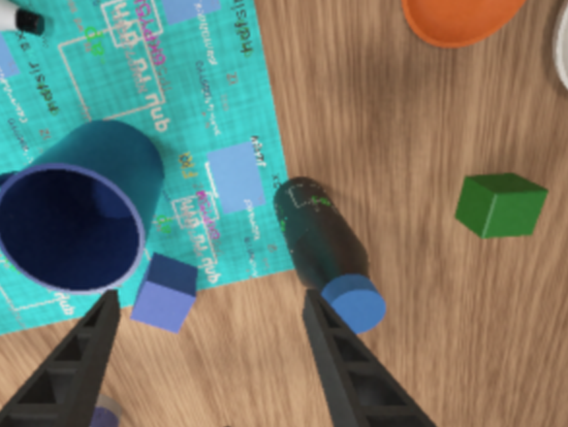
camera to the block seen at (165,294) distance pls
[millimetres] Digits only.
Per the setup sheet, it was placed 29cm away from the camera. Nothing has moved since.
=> 290
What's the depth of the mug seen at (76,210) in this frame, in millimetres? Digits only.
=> 273
